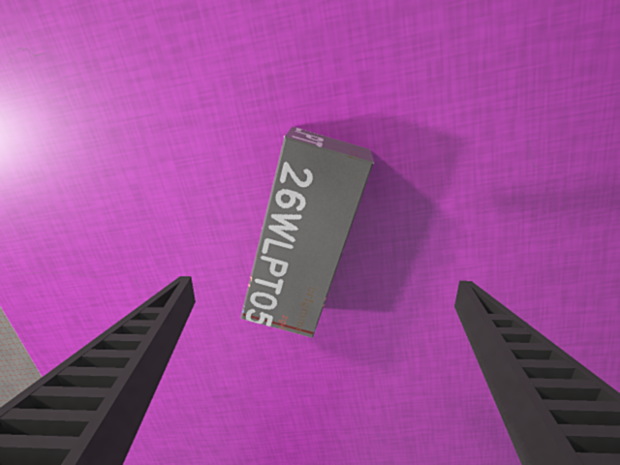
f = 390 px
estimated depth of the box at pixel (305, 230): 0.159 metres.
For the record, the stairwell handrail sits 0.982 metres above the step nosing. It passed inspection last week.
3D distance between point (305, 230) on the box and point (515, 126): 0.097 metres.
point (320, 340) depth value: 0.213 metres.
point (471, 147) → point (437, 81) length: 0.031 metres.
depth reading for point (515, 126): 0.161 metres.
